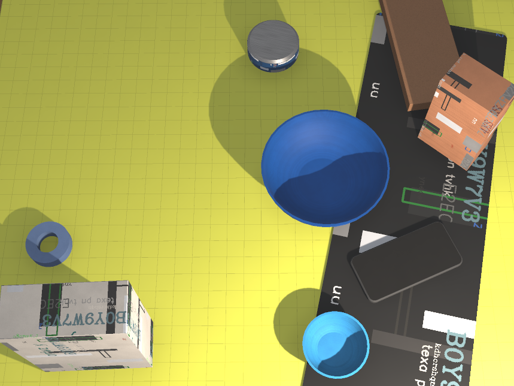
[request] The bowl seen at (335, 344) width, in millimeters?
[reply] 89 millimetres.
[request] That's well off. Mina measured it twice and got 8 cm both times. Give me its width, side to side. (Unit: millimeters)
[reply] 80 millimetres.
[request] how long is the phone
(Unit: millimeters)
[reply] 136 millimetres.
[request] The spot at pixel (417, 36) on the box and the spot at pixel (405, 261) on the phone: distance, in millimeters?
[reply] 343 millimetres.
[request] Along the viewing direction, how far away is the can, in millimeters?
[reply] 1091 millimetres.
